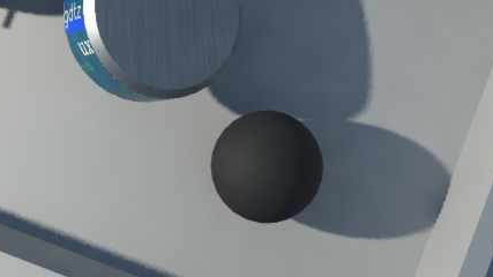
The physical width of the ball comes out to 55 mm.
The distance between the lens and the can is 590 mm.
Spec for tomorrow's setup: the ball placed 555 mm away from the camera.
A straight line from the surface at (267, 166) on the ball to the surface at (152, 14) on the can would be 92 mm long.
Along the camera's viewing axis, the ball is 596 mm out.
